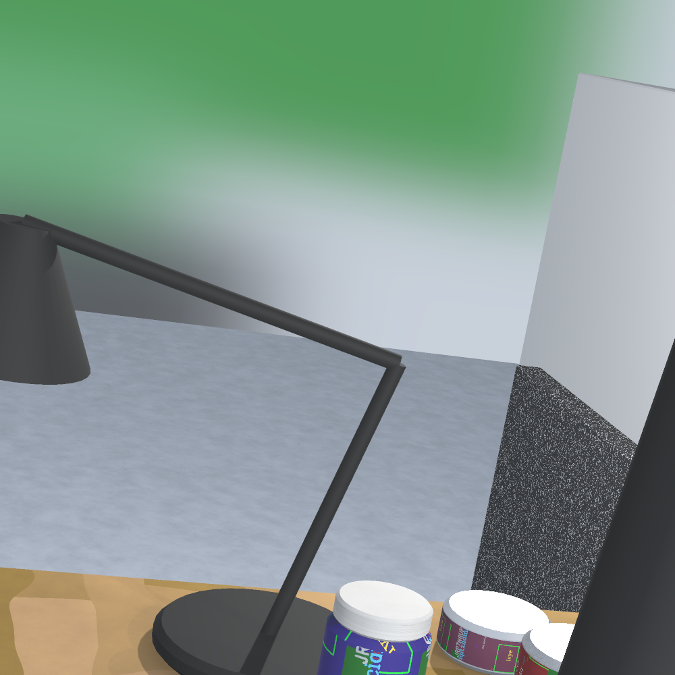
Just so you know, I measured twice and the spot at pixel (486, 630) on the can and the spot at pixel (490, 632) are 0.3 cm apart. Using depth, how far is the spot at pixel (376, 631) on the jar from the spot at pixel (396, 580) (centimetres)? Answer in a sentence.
Taking depth into account, the spot at pixel (376, 631) on the jar and the spot at pixel (396, 580) are 221.7 cm apart.
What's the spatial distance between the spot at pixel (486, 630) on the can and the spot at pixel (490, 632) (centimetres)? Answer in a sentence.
Taking depth into account, the spot at pixel (486, 630) on the can and the spot at pixel (490, 632) are 0.3 cm apart.
